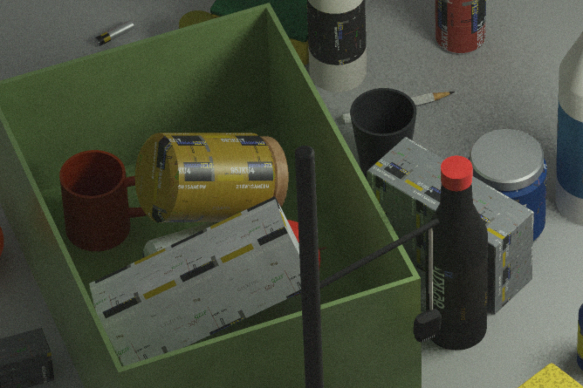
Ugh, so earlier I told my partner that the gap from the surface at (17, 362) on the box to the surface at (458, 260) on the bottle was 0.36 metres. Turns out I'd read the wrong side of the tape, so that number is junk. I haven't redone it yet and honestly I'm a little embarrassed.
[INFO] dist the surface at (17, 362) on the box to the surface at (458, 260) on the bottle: 0.44 metres
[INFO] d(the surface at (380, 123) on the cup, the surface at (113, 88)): 0.28 metres
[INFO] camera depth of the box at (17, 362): 3.72 metres
